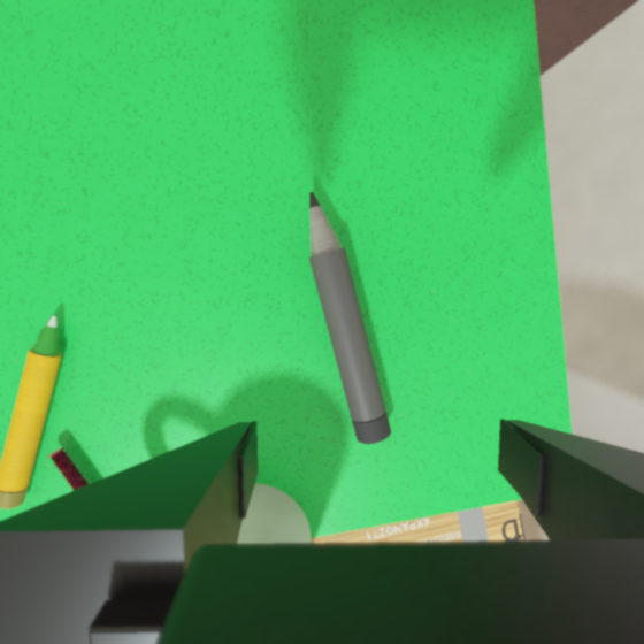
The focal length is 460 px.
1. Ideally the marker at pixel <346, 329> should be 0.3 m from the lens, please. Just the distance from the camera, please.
Around 0.223 m
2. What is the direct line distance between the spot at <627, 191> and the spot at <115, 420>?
Around 0.539 m
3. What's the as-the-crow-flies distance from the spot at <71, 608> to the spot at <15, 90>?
Around 0.241 m
